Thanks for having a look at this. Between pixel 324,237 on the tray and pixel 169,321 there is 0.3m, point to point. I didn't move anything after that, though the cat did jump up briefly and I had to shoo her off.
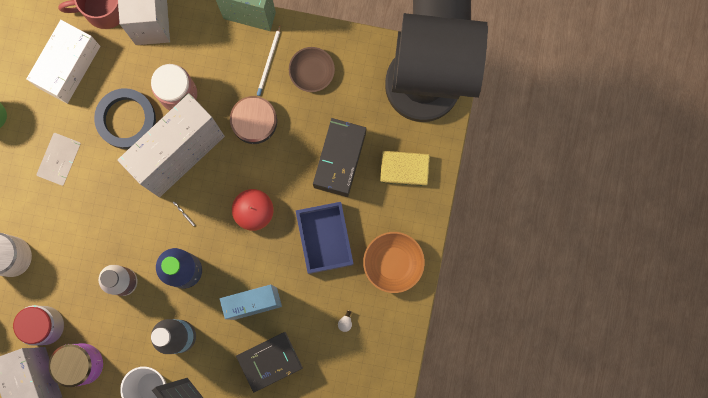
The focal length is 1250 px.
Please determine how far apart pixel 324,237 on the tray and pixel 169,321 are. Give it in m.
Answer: 0.3m
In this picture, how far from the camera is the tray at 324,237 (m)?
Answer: 2.1m
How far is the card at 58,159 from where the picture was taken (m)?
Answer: 2.1m
